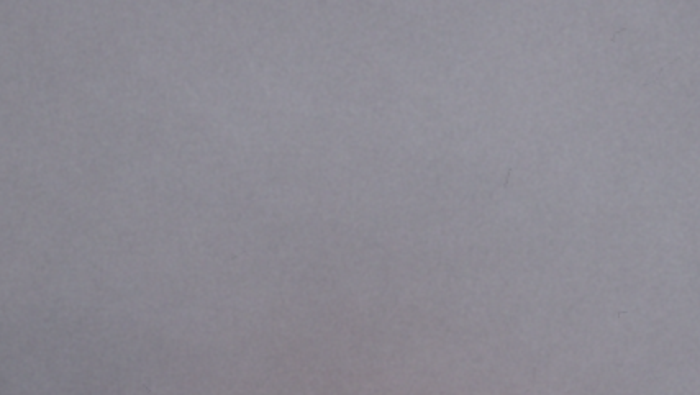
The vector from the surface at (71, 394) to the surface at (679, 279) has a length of 12.6 centimetres.
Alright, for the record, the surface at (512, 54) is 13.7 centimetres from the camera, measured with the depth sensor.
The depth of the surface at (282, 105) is 14.1 centimetres.
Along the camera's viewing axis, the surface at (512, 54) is 13.7 centimetres out.
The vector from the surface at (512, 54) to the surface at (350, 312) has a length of 5.8 centimetres.
